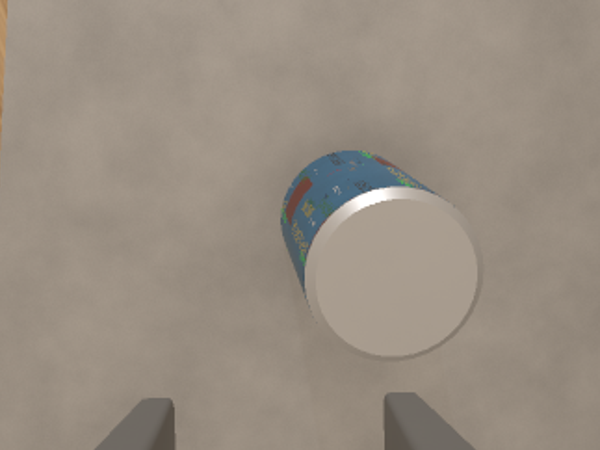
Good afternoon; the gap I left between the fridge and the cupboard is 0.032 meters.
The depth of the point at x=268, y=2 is 0.382 meters.
